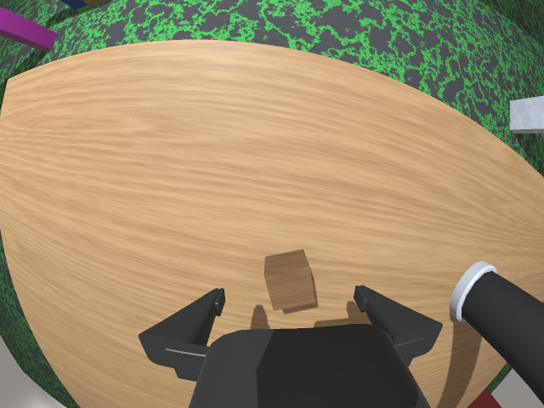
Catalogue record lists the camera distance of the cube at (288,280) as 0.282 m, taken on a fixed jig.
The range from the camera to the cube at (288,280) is 0.282 m.
